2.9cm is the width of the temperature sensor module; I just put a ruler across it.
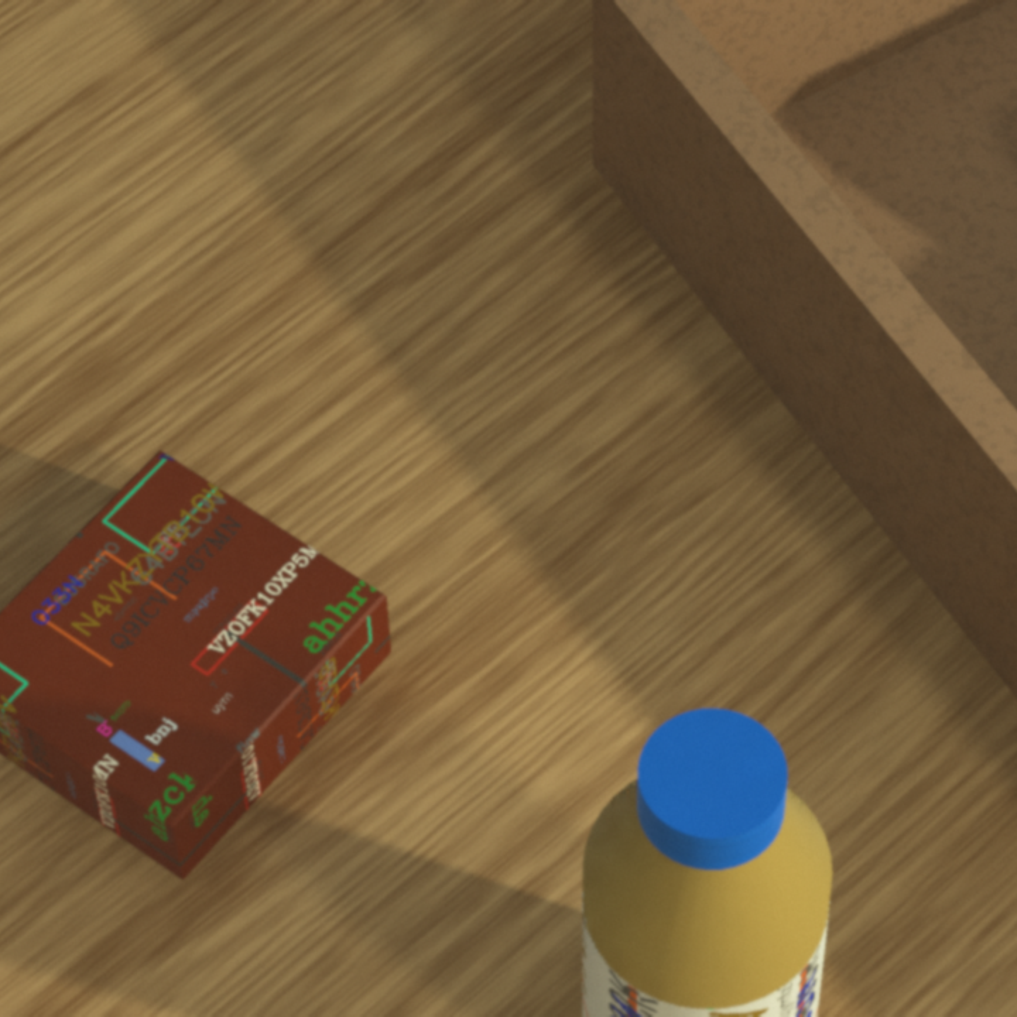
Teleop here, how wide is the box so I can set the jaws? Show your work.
Distance from the camera ≈ 90.5 cm
Opposite edges: (51, 788), (285, 531)
Size in pixels = √((285 − 51)² + (788 − 531)²) = 348 px
Focal length ≈ 3800 px
Physical size = distance from the camera × size in pixels ÷ focal length = 90.5 × 348 ÷ 3800 = 8.3 cm
